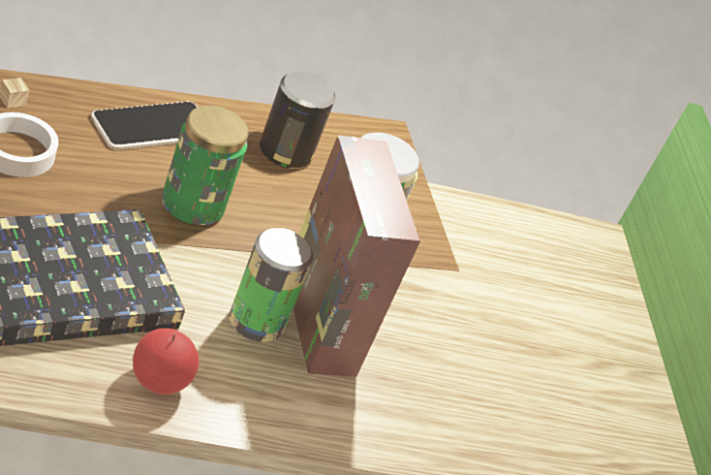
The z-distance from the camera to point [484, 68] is 12.2 feet.
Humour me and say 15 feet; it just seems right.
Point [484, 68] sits 12.2 feet from the camera.
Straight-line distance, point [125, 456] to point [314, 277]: 3.2 feet.
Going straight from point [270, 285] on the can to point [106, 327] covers 0.6 feet.
